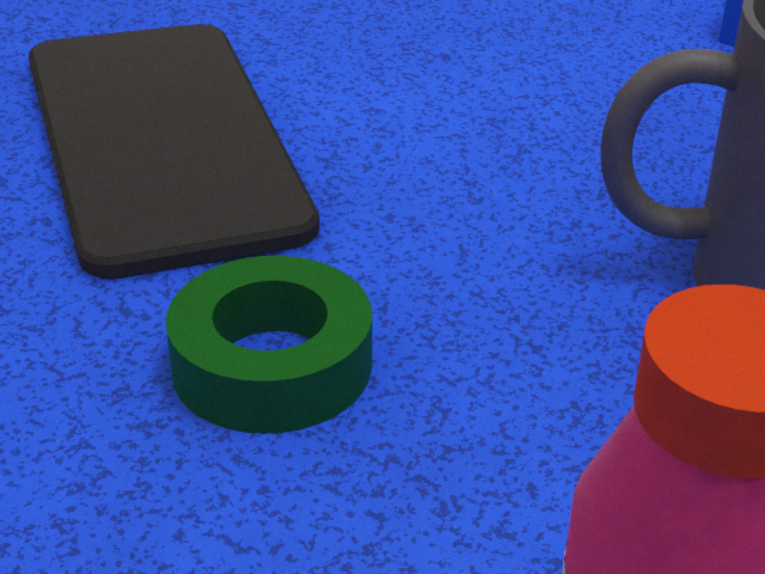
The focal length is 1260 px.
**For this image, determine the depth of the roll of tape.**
The roll of tape sits about 333mm away.

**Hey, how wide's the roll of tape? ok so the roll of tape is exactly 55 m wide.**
About 55mm, going by the photo. Is 55 m a typo?

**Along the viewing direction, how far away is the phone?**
Approximately 441mm.

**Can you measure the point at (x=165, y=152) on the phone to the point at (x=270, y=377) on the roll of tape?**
Estimated: 141mm.

